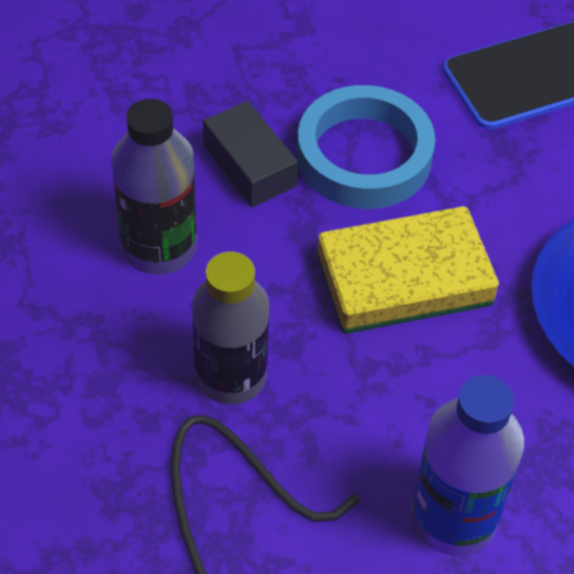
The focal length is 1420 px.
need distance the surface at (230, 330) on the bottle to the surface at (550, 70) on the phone Looks like 395 mm.
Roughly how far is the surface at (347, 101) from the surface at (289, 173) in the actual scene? Roughly 83 mm in a straight line.
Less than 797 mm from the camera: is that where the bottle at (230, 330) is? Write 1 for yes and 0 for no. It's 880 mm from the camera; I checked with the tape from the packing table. 0
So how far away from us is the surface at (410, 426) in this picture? 945 mm from the camera.
